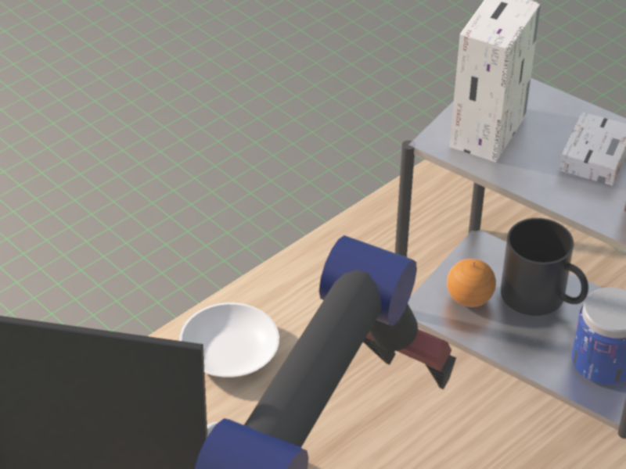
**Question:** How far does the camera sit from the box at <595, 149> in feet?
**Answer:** 6.4

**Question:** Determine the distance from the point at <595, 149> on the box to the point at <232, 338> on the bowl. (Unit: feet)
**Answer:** 1.8

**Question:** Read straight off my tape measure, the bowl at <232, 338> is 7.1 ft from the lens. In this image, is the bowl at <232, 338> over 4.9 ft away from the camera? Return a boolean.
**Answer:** true

